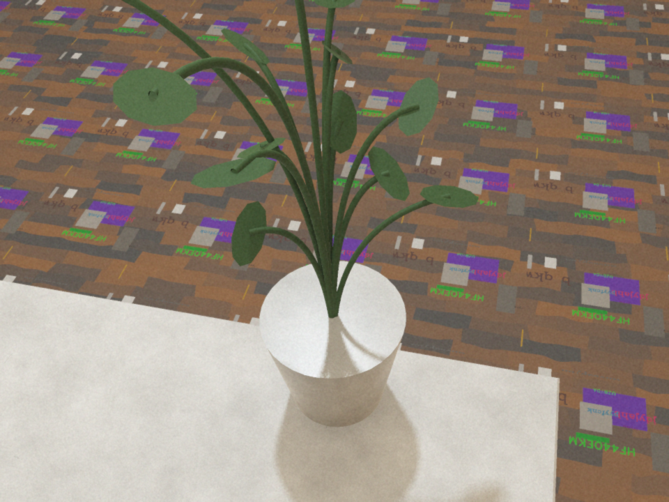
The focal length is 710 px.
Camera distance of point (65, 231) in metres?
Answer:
1.948 m
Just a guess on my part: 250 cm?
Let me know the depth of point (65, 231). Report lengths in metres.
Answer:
1.948 m
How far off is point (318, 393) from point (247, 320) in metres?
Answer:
1.241 m
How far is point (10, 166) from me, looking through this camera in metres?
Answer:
2.148 m
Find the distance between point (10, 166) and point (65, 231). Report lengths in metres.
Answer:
0.374 m
